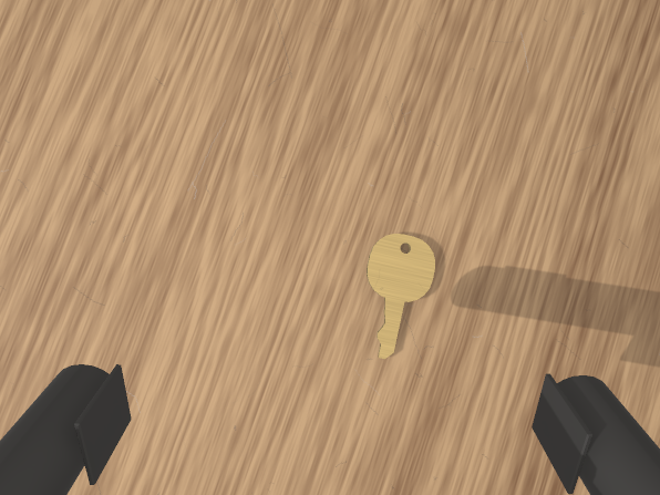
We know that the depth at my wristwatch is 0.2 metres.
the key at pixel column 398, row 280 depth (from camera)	0.16 metres.
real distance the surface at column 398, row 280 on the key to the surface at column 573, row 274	0.07 metres.
